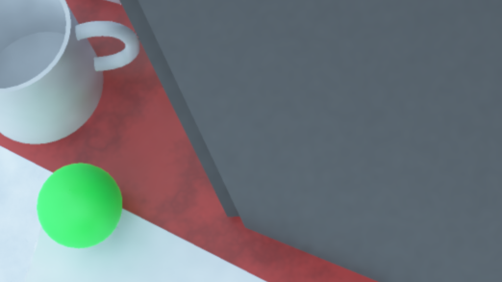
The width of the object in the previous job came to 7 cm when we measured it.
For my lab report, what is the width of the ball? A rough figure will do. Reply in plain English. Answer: The ball: about 6 cm.
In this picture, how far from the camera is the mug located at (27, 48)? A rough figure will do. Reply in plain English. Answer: Looks like 105 cm.
